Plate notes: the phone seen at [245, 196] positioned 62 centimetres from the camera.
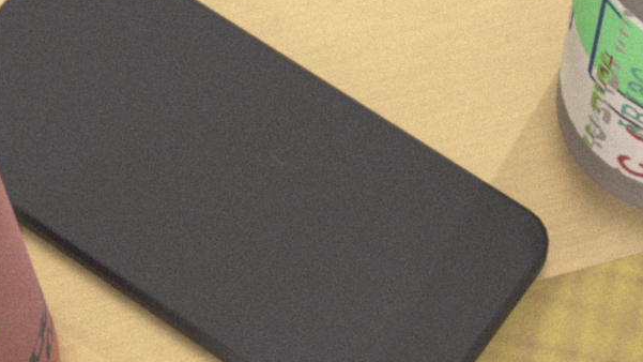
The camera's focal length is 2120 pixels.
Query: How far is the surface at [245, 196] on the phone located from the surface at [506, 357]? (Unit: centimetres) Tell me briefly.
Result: Straight line: 9 centimetres.
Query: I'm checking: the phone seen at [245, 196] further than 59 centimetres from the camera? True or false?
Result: true
